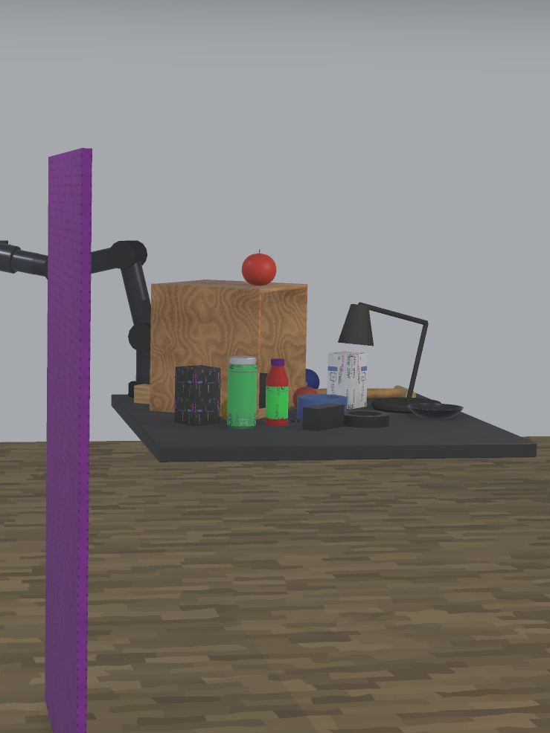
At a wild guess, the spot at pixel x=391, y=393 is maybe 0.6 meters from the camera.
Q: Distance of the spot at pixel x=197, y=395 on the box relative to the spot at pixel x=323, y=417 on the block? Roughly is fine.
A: 0.3 meters
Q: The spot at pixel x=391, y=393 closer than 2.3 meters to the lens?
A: No
